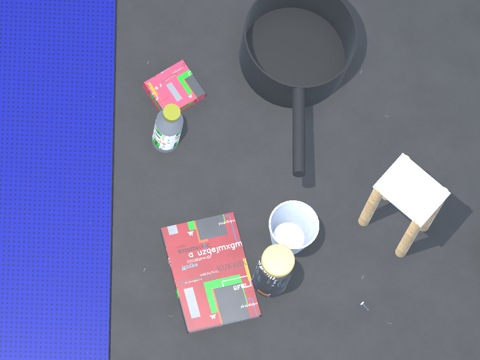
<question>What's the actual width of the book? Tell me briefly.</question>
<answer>About 0.13 m.</answer>
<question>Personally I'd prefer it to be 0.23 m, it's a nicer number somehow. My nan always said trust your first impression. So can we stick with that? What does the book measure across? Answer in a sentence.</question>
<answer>I'd estimate 0.13 m.</answer>
